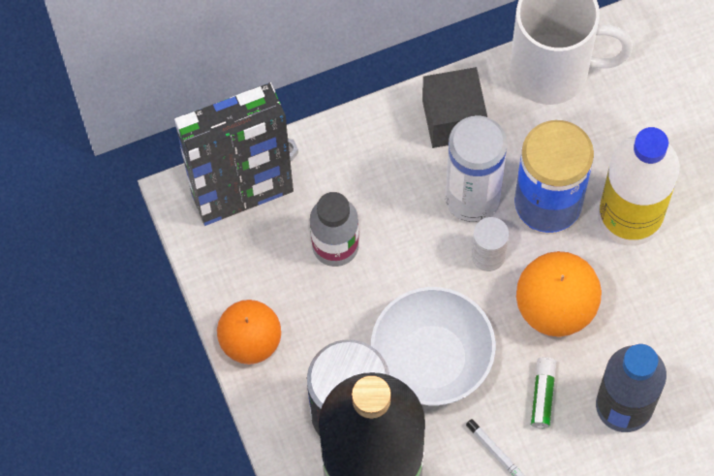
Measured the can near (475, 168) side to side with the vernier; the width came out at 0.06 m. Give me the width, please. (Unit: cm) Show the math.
Physical span ≈ 6.0 cm (given)
No estimate is needed, so the answer is 6.0 cm.
